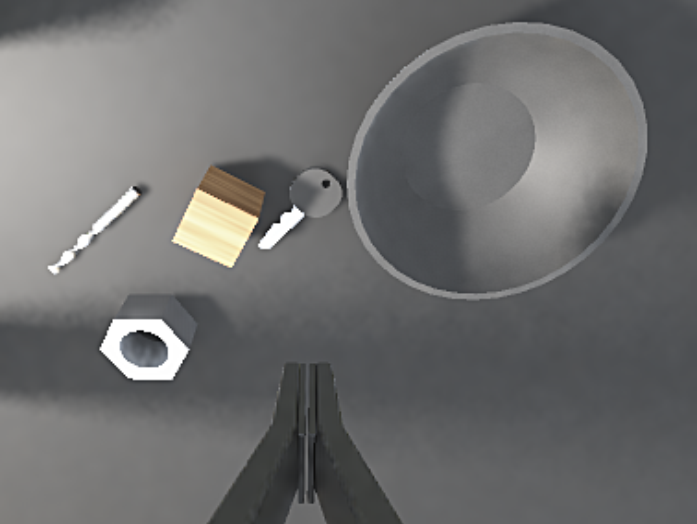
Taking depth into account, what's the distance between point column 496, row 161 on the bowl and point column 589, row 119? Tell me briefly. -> About 37 millimetres apart.
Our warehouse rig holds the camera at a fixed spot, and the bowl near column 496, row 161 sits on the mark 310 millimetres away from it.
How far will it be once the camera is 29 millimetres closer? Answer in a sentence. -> It works out to 281 millimetres.
